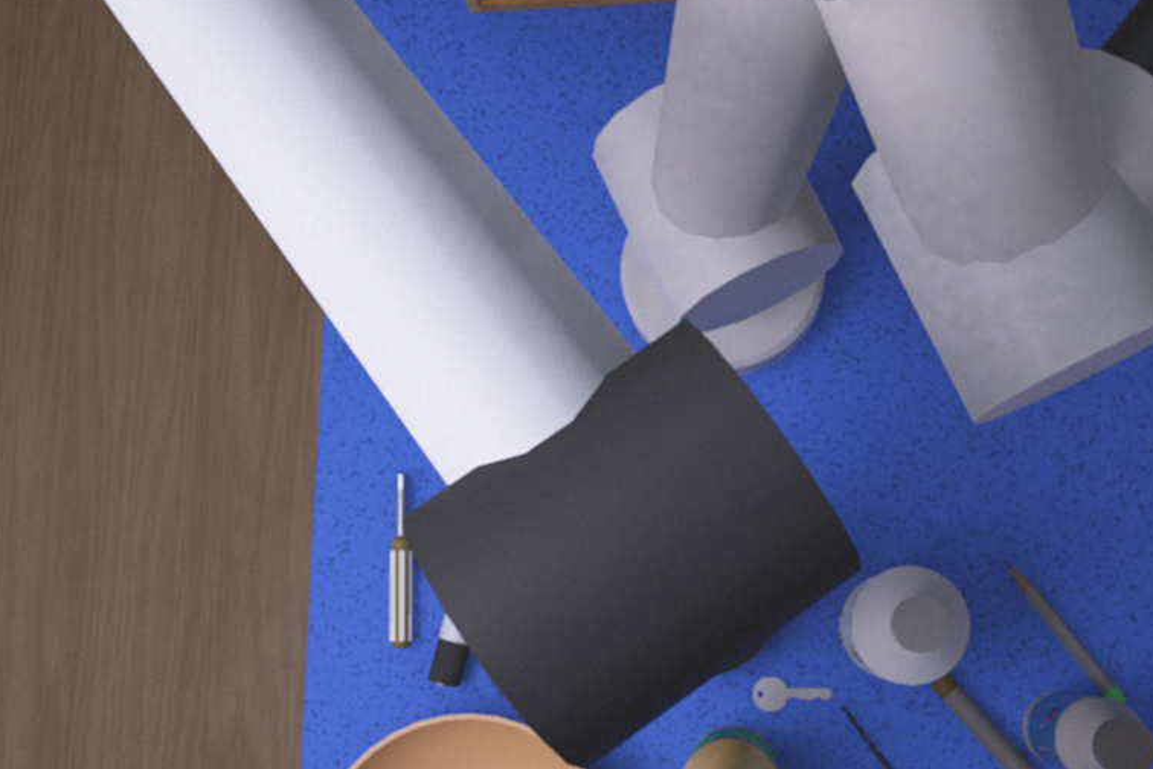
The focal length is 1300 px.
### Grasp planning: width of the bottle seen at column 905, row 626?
6.9 centimetres

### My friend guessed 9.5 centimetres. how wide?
6.9 centimetres

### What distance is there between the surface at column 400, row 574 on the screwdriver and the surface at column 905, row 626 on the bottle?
33.8 centimetres

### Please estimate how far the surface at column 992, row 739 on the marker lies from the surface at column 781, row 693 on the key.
13.3 centimetres

